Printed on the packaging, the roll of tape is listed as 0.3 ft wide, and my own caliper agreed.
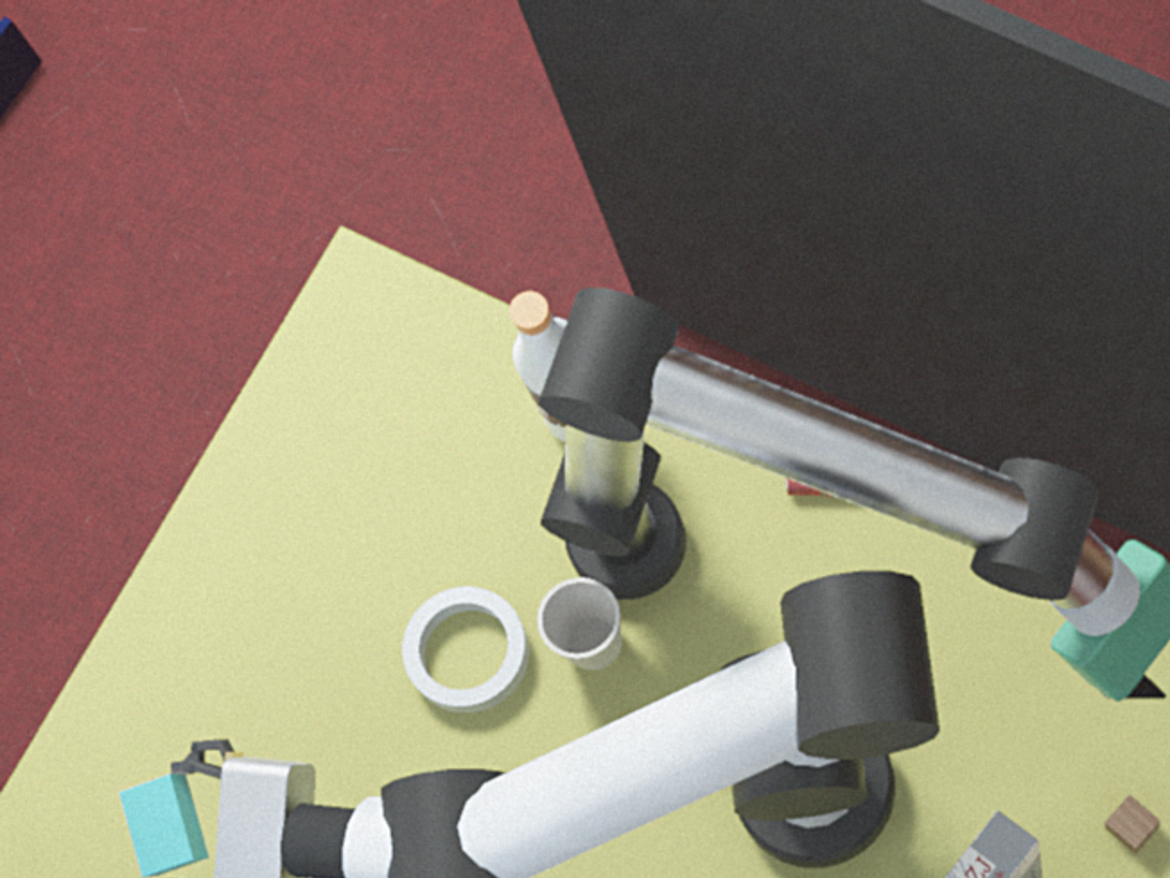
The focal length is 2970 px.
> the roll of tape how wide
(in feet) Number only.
0.3
